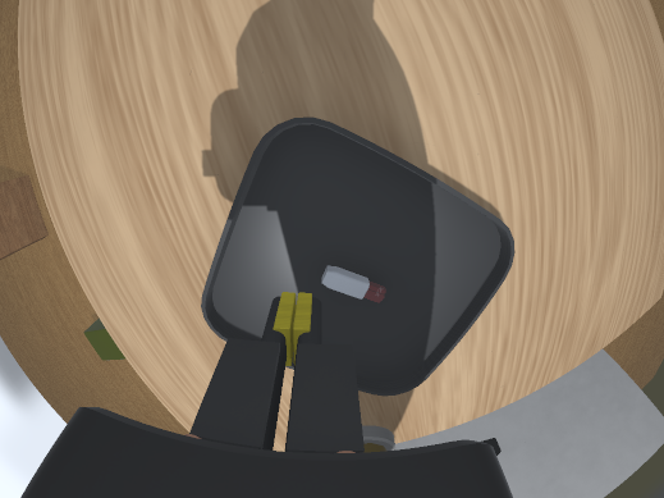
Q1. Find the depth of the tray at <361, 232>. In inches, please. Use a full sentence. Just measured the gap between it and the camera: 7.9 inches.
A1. The distance from the camera to the tray at <361, 232> is 7.9 inches.

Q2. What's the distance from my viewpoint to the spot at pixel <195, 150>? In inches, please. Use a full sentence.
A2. The camera sees the spot at pixel <195, 150> at a depth of 7 inches.

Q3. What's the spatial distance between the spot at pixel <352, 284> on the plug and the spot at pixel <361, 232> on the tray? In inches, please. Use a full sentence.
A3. The straight-line distance between the spot at pixel <352, 284> on the plug and the spot at pixel <361, 232> on the tray is 1.5 inches.

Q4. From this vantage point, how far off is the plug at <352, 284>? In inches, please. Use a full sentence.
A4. The camera is separated from the plug at <352, 284> by 7.9 inches.

